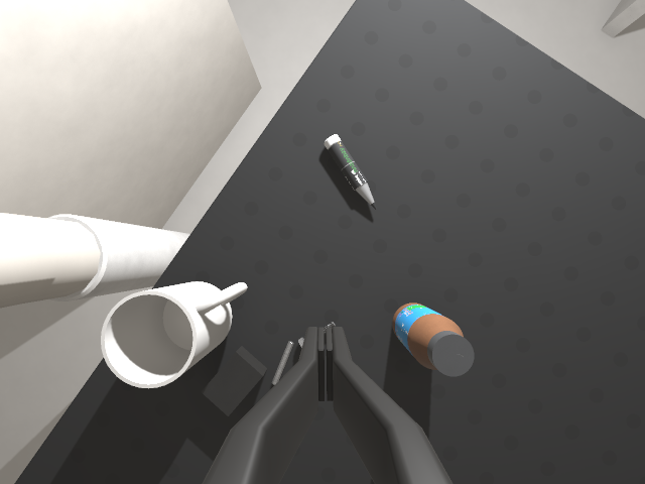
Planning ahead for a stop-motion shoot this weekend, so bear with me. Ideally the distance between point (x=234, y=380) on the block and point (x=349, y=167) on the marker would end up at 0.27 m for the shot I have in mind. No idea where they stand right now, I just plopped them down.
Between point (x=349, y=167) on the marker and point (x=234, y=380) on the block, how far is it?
~0.242 m

